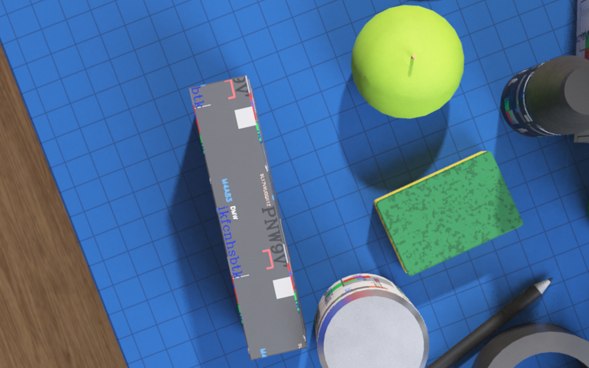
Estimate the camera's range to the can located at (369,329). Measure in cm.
~73.5 cm

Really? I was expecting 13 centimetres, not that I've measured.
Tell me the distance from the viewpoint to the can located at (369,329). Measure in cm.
~73.5 cm

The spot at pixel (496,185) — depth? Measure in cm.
~81.2 cm

